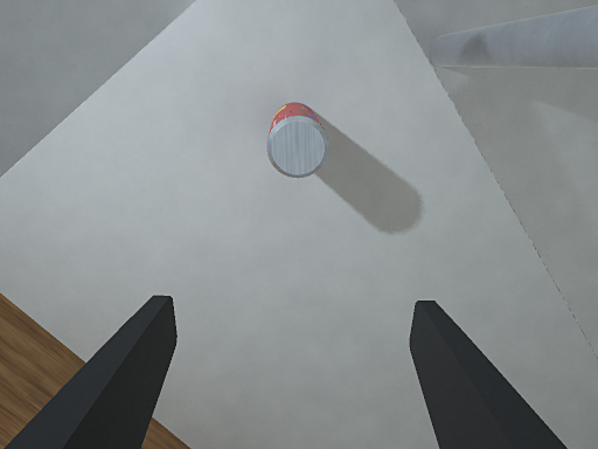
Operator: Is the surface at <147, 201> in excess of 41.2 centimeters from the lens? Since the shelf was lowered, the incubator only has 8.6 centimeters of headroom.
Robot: Yes.
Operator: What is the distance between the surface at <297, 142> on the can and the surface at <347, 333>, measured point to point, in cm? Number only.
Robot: 33.6
